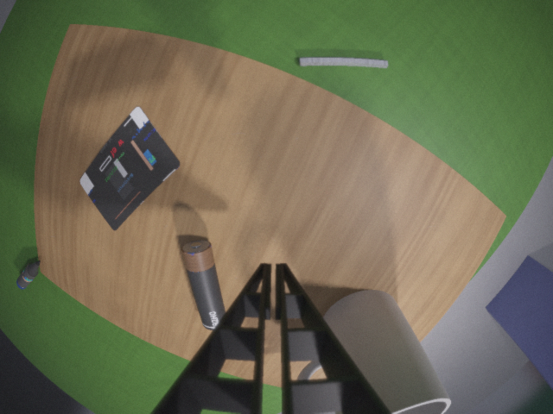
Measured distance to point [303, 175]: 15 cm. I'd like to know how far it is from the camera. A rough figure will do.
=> 15 cm
